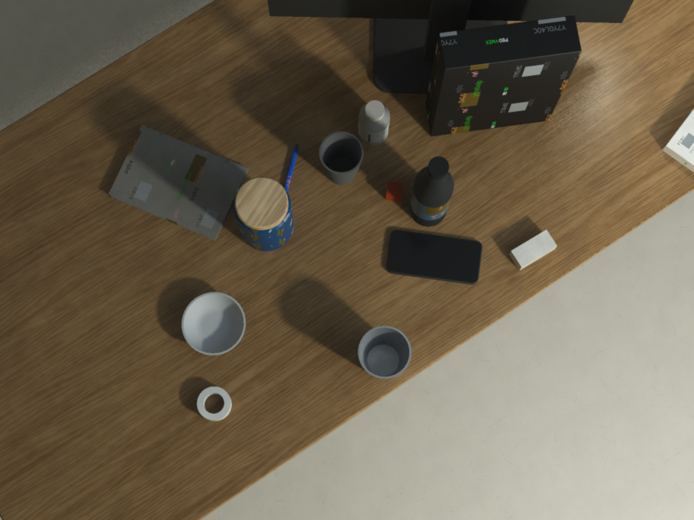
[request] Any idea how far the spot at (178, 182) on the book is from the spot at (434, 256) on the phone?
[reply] 43 cm
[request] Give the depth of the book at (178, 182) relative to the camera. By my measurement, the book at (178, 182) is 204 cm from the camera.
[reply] 204 cm
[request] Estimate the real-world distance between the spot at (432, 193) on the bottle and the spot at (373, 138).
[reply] 19 cm
